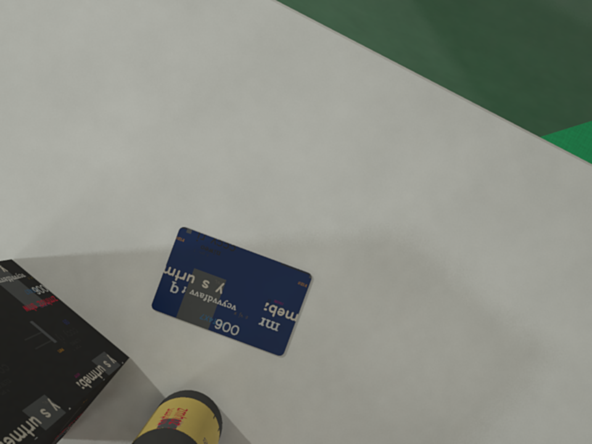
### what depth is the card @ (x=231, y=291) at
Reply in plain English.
Depth: 0.359 meters.

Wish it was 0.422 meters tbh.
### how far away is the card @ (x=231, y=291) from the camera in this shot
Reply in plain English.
About 0.359 meters from the camera.

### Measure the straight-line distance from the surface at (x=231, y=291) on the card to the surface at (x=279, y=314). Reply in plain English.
Approximately 0.032 meters.

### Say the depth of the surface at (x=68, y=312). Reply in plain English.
Estimated at 0.352 meters.

